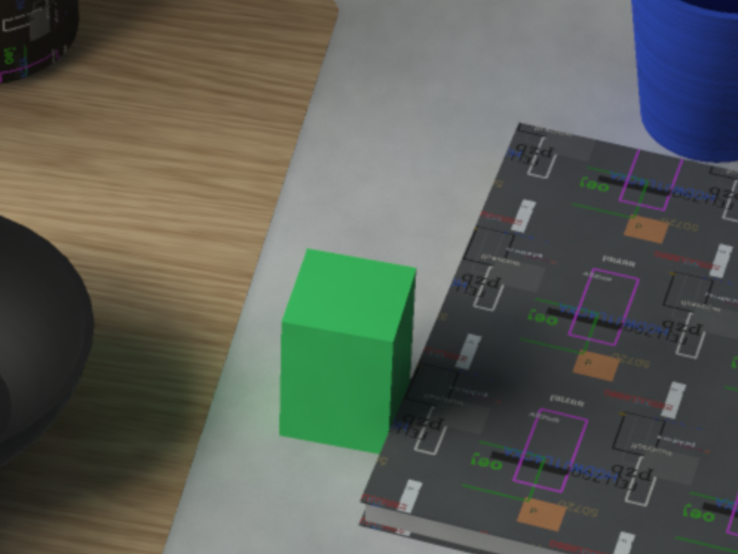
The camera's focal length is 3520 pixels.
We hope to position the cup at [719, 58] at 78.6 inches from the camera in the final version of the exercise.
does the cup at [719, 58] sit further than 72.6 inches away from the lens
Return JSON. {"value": false}
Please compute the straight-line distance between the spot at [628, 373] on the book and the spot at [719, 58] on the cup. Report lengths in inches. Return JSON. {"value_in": 5.1}
